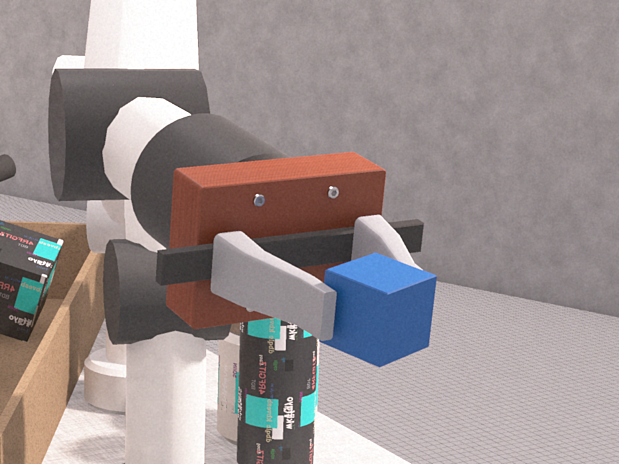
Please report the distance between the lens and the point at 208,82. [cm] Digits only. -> 510.4
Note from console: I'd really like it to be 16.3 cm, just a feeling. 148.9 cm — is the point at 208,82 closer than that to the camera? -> No
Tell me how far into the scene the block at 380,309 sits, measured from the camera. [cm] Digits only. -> 61.3
